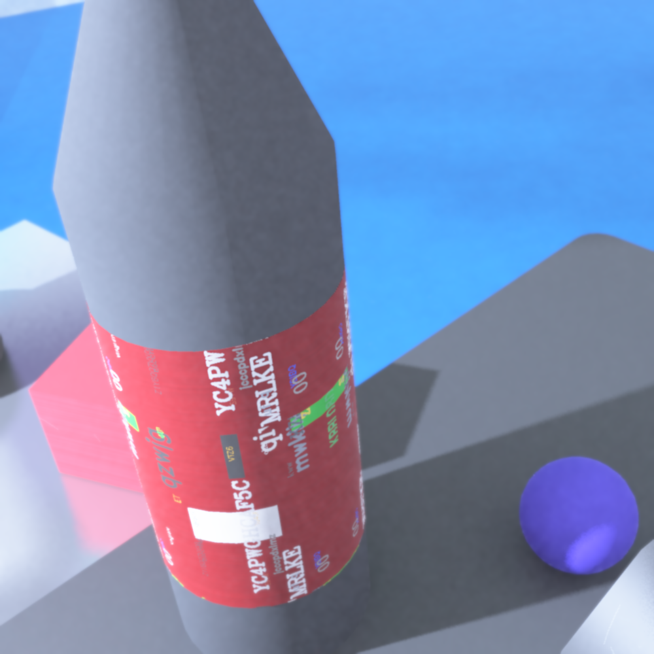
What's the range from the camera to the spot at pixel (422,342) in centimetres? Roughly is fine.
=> Roughly 46 cm
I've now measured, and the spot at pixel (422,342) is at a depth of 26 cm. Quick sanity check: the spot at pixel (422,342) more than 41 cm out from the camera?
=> No
